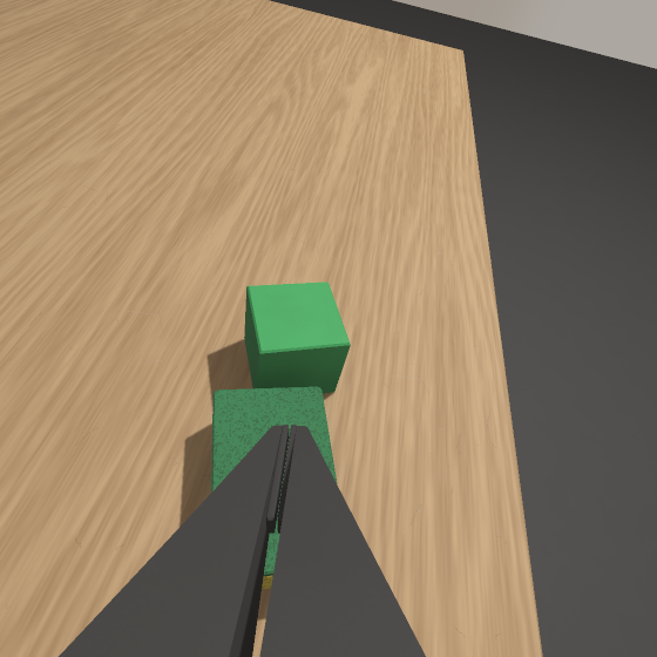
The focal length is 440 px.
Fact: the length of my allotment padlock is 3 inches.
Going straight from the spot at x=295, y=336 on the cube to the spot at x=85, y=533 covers 6 inches.
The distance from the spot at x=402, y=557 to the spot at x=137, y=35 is 31.5 inches.
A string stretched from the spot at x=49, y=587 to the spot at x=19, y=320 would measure 7.1 inches.
